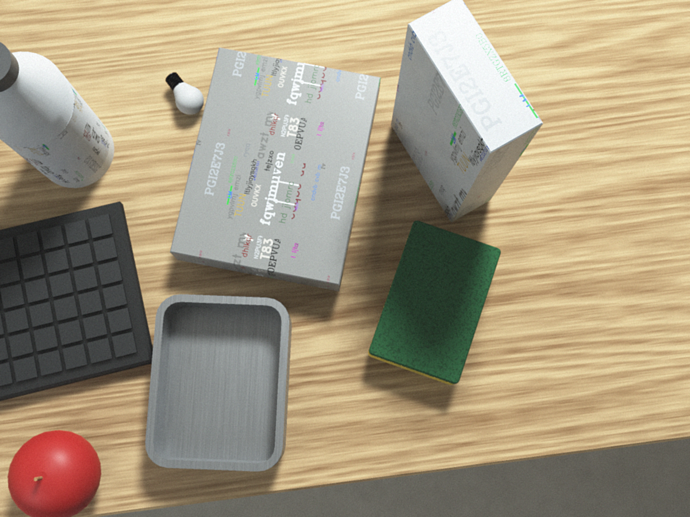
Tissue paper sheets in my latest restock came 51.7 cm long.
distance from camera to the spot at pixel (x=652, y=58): 69.4 cm.
